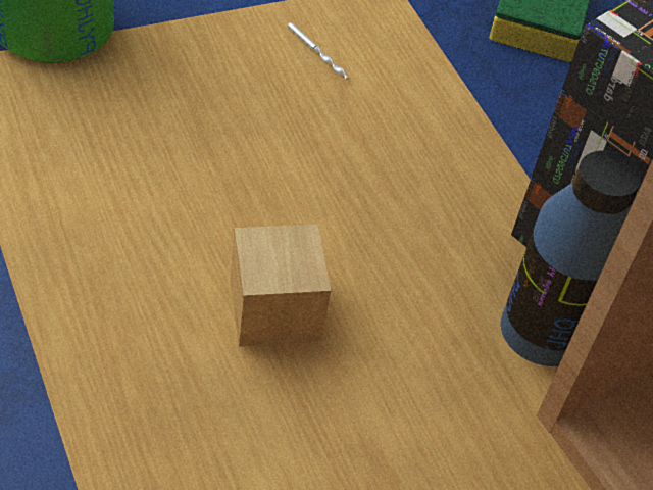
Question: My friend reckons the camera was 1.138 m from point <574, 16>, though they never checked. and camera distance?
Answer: 0.82 m from the camera.

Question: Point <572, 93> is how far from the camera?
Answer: Approximately 0.626 m.

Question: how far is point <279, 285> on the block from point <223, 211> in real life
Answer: Around 0.103 m, point to point.

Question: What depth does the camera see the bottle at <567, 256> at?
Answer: Roughly 0.595 m from the viewpoint.

